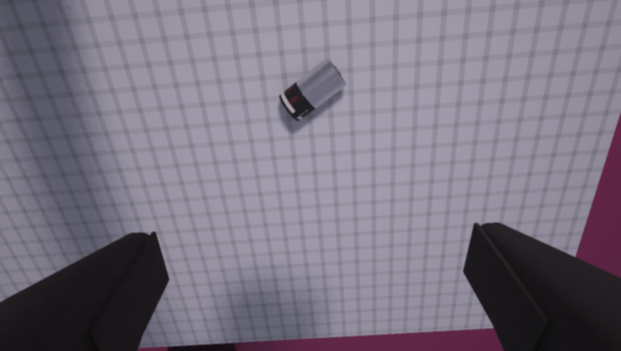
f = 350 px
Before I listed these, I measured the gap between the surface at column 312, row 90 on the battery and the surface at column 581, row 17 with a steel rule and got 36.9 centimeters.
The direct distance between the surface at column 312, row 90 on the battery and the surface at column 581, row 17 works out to 36.9 centimeters.
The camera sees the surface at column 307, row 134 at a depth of 53.4 centimeters.
